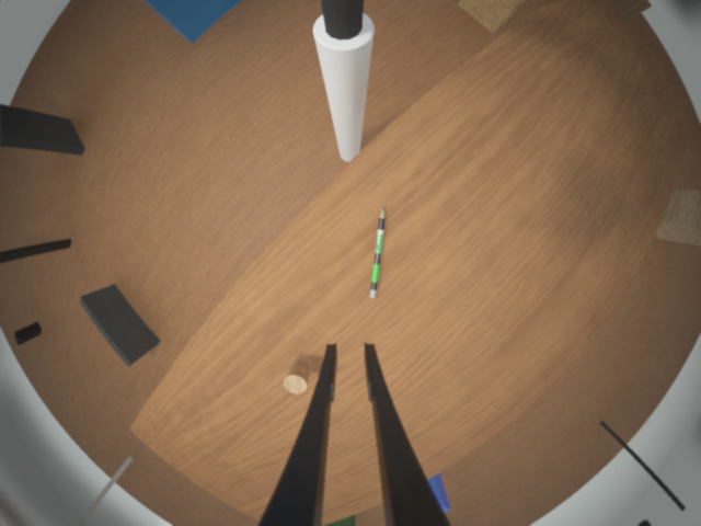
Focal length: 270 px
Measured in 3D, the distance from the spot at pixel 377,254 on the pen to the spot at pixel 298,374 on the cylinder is 19.6 centimetres.
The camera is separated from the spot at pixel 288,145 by 117.1 centimetres.
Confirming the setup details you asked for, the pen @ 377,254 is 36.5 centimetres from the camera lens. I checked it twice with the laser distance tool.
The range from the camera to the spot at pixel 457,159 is 34.8 centimetres.
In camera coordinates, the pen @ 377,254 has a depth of 36.5 centimetres.
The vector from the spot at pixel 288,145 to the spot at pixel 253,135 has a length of 19.1 centimetres.
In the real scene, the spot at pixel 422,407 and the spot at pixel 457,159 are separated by 40.6 centimetres, point to point.
